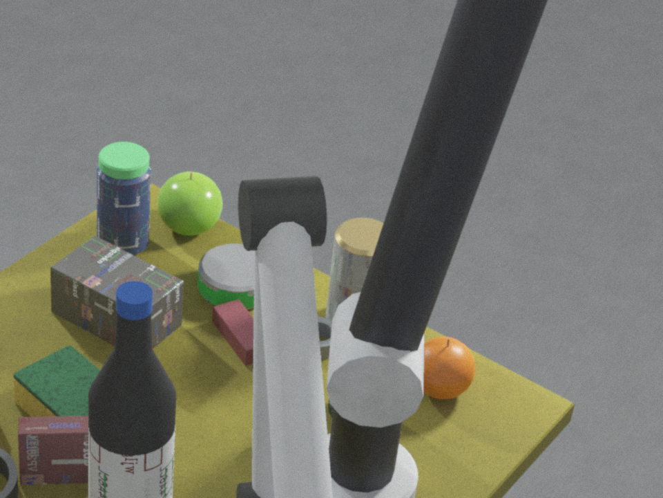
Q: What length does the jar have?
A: 0.12 meters
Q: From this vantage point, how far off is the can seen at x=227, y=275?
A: 1.75 meters
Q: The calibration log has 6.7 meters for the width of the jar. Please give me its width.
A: I think there's been a mix-up: it looks like 0.06 meters, not 6.7 meters.
